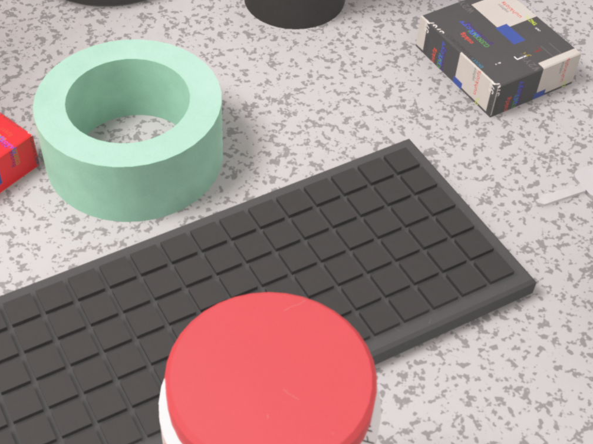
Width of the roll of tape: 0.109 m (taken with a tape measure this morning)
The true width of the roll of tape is 0.109 m.
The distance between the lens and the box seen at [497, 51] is 0.651 m.
